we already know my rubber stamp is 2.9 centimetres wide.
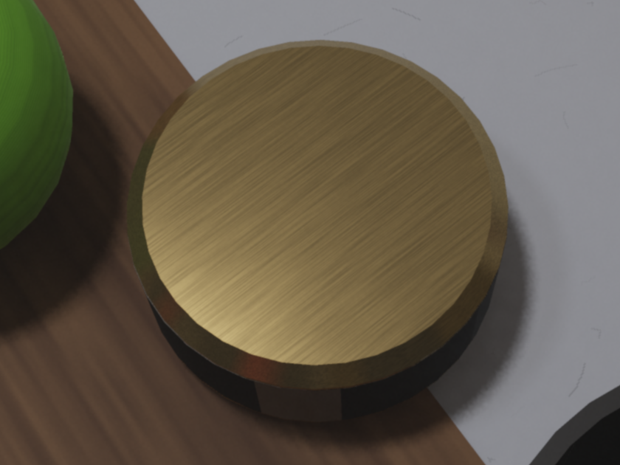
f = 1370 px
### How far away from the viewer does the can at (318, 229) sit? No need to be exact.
30 centimetres

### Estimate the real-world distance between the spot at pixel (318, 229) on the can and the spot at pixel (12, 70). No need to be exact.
7 centimetres

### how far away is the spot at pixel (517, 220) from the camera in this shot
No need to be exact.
34 centimetres

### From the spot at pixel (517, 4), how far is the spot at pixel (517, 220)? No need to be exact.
6 centimetres

